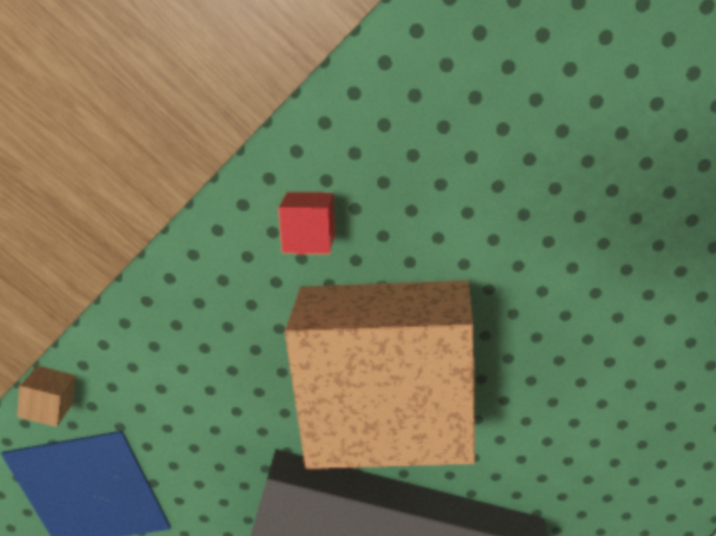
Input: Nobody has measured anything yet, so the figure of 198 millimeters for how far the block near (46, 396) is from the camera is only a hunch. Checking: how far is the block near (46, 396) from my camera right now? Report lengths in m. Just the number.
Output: 0.475
